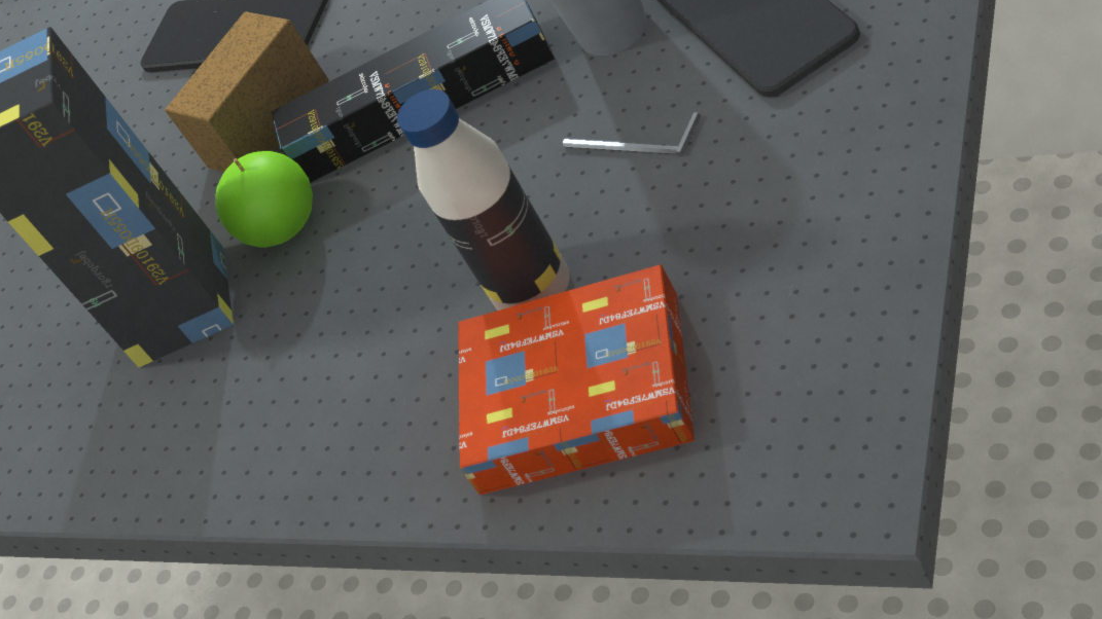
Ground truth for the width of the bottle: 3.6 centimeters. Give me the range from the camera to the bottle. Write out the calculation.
Physical span ≈ 3.6 cm (from the question)
Edges: (440, 222), (515, 177)
Span in the image = √((515 − 440)² + (222 − 177)²) = 87 px
Focal length ≈ 1800 px
Depth = focal length × physical span ÷ span in the image = 1800 × 3.6 ÷ 87 = 74.5 cm
